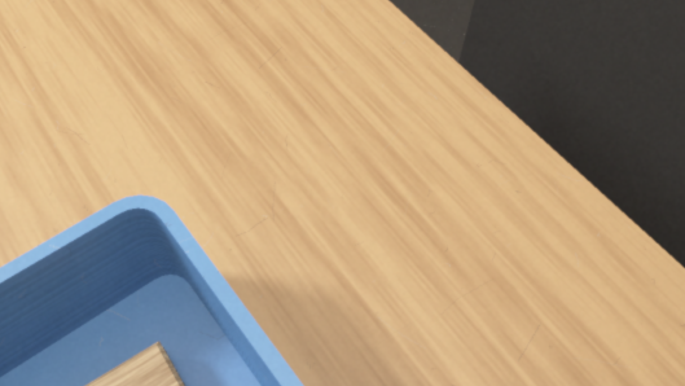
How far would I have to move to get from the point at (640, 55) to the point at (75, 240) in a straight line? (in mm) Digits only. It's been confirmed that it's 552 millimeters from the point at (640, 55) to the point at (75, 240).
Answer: 552
